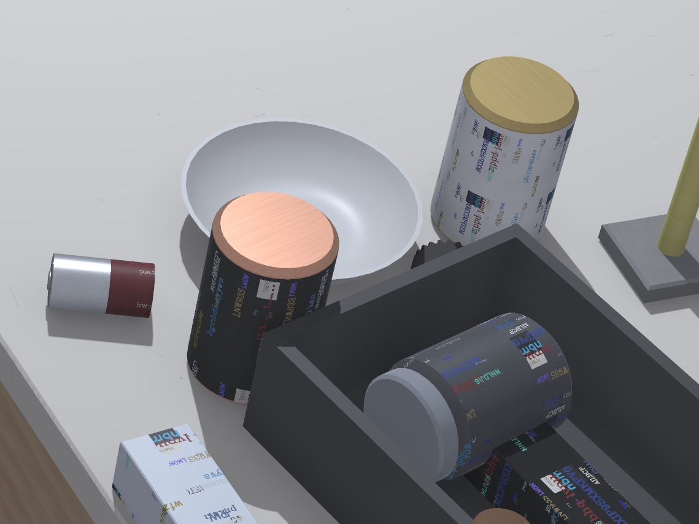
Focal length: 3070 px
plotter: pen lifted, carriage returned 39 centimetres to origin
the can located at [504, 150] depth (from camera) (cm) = 189
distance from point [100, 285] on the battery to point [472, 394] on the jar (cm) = 24
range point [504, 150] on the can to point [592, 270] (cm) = 12
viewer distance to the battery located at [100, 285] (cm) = 182
